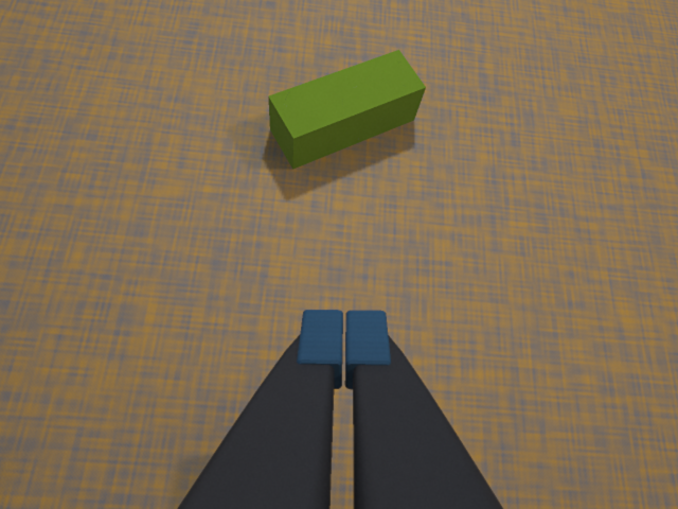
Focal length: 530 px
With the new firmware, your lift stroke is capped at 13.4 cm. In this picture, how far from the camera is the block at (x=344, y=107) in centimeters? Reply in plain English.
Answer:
Around 31.7 cm.
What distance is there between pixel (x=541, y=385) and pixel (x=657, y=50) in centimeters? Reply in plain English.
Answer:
Roughly 29.4 cm in a straight line.
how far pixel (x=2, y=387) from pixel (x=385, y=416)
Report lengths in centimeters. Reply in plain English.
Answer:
Estimated: 25.5 cm.
